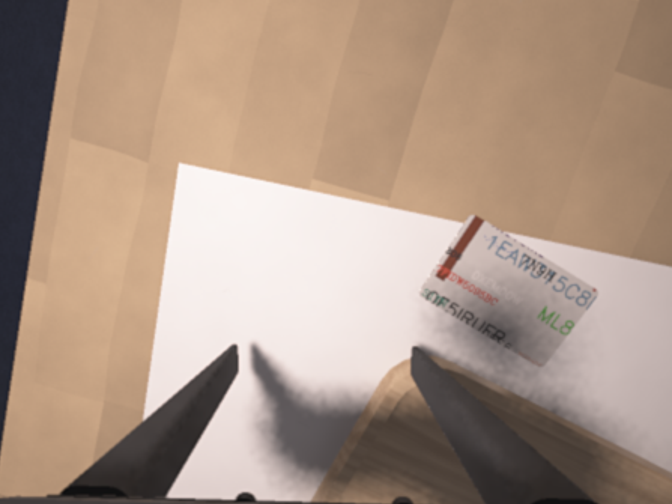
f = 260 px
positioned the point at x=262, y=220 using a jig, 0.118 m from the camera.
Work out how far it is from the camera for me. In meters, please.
0.118 m
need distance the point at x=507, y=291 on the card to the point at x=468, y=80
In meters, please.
approx. 0.094 m
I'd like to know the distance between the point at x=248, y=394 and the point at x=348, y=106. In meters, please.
approx. 0.144 m
